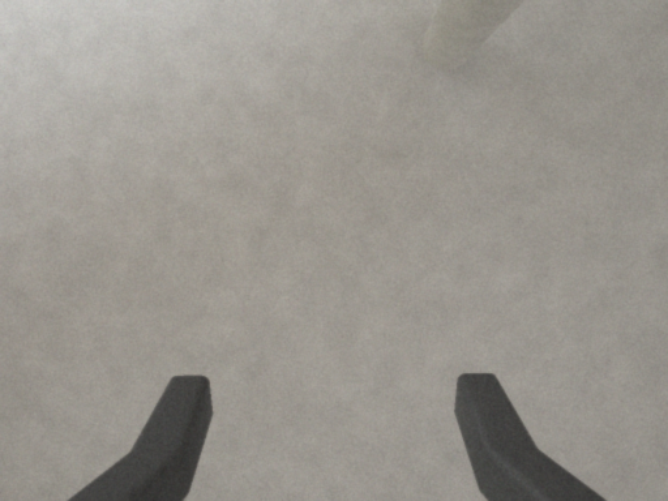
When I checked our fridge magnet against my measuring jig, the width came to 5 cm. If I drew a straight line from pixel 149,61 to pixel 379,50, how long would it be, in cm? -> 43.4 cm
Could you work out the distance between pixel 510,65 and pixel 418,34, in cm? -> 18 cm
